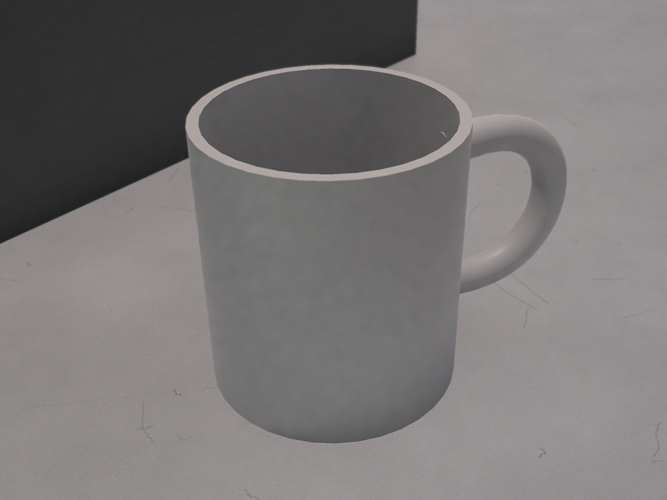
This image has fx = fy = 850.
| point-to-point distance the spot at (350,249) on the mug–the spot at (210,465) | 2.7in |
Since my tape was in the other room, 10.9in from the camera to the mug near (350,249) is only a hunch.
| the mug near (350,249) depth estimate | 7.3in |
